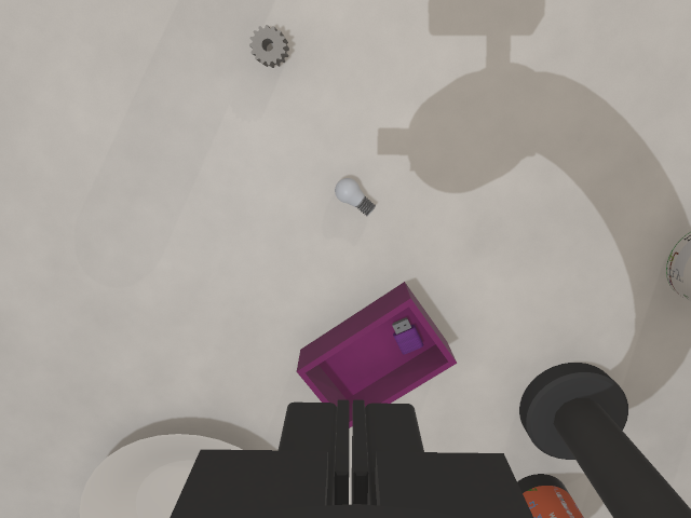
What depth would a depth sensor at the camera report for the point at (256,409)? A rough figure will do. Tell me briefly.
Estimated at 0.43 m.

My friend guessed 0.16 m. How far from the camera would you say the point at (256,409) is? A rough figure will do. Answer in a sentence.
I'd estimate 0.43 m.

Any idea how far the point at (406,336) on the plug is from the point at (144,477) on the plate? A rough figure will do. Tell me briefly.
Straight line: 0.29 m.

